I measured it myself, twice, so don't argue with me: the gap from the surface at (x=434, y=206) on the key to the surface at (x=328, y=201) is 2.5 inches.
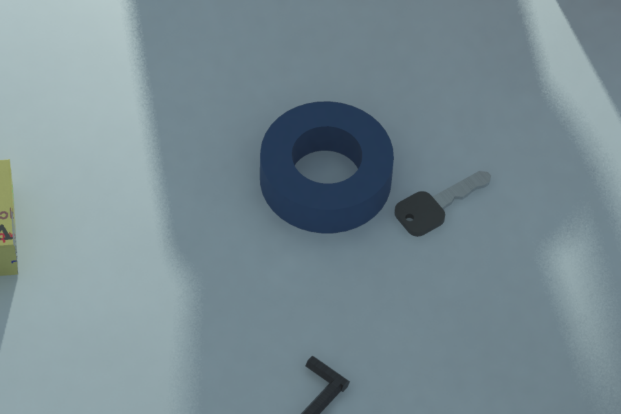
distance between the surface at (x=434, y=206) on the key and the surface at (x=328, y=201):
2.5 inches
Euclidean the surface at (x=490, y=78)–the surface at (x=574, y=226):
4.4 inches
